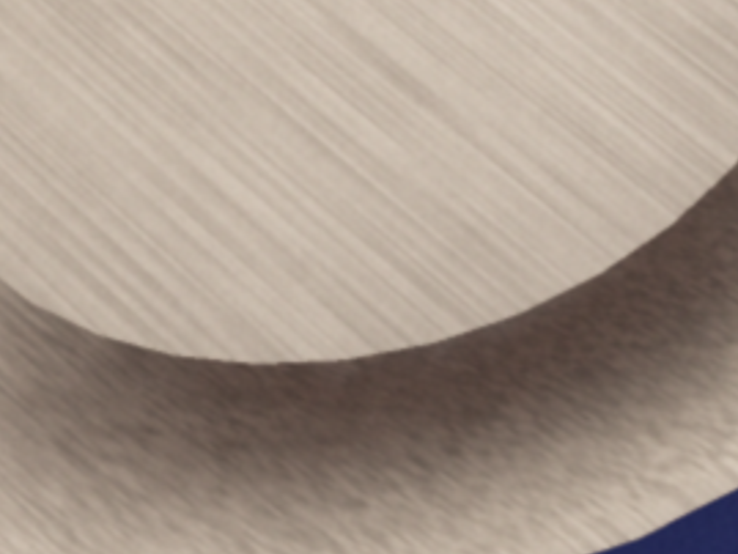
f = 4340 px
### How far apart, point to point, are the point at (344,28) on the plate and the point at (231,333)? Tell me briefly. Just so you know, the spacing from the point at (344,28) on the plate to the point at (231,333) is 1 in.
Straight line: 1 in.

